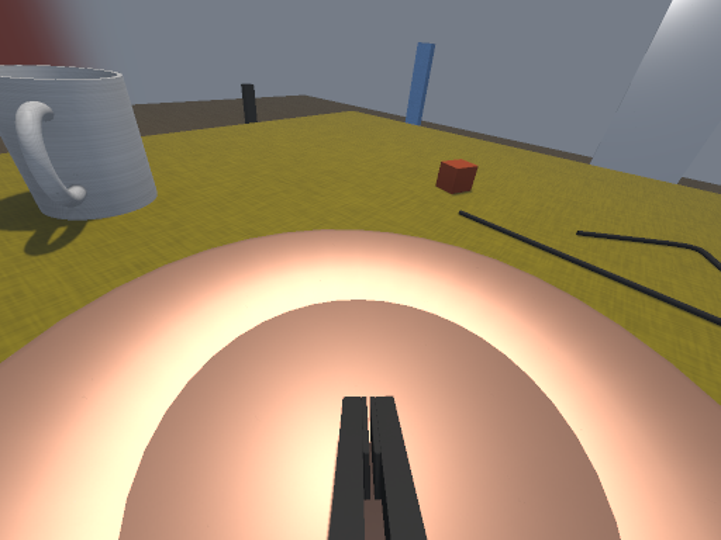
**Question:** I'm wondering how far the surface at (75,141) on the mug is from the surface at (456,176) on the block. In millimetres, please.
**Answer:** approximately 306 mm

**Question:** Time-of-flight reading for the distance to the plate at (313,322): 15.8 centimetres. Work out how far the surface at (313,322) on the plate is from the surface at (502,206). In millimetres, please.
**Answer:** approximately 250 mm

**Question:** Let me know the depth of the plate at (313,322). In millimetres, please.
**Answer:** 158 mm

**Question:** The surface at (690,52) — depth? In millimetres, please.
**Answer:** approximately 1597 mm

